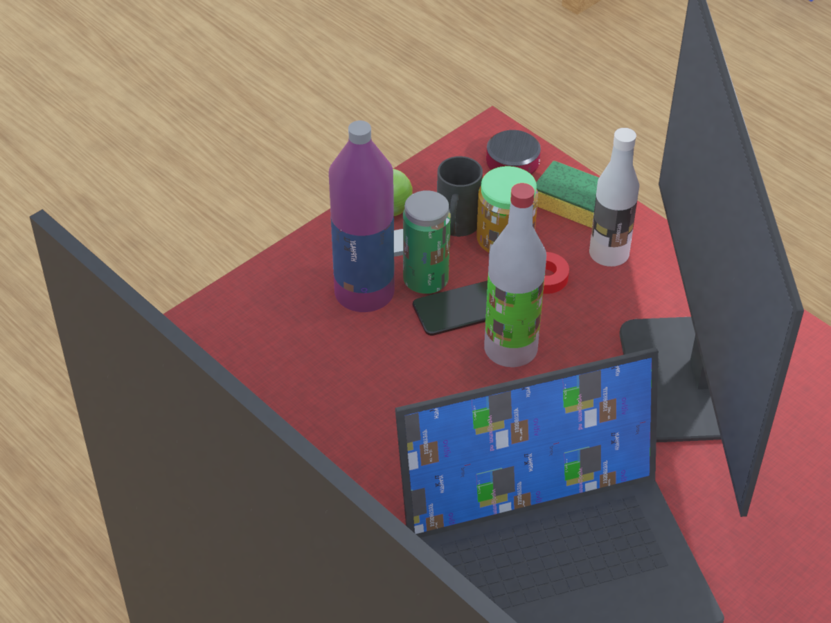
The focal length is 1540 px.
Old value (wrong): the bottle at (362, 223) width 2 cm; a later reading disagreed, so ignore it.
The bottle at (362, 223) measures 9 cm across.
